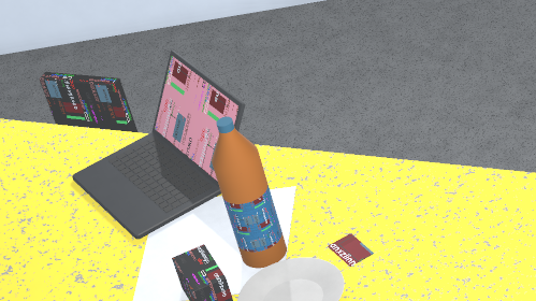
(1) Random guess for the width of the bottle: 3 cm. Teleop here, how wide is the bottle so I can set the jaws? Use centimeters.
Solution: 9
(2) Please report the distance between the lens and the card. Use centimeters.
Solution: 348
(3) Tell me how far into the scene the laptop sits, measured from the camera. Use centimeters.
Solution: 384
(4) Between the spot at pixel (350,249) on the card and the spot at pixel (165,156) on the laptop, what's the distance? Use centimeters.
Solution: 56
